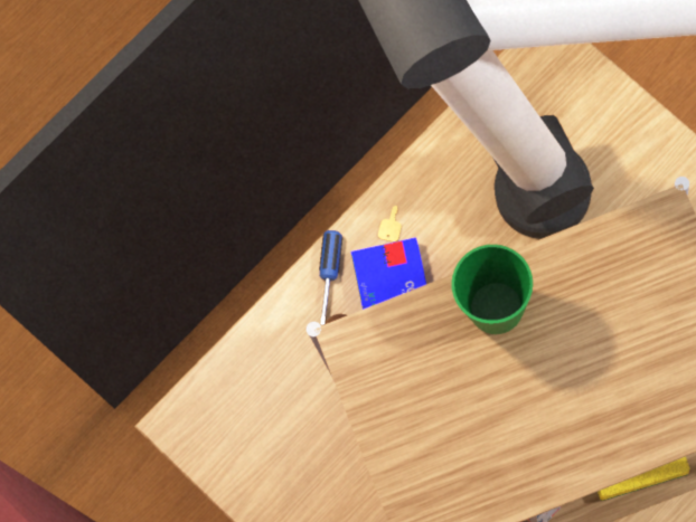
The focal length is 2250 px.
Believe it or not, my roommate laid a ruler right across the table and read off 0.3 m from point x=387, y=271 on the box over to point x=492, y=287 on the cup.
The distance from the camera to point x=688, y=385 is 2.2 m.
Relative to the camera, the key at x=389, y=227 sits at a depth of 2.6 m.
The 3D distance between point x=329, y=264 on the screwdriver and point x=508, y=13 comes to 0.7 m.
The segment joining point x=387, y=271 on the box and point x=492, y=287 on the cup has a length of 0.3 m.
